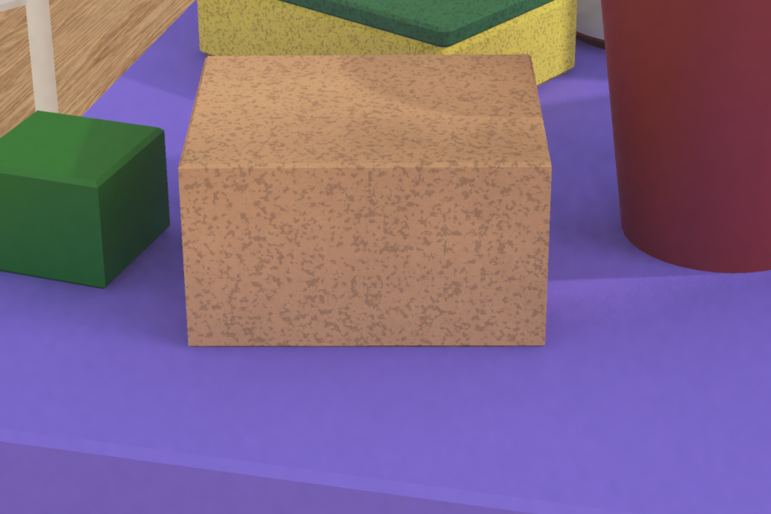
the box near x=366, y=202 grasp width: 8.3 centimetres
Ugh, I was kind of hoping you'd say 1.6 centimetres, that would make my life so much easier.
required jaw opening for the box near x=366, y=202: 8.3 centimetres
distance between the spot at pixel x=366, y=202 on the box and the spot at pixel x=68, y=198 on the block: 8.1 centimetres
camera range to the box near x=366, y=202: 42.2 centimetres
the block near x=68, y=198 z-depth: 45.8 centimetres
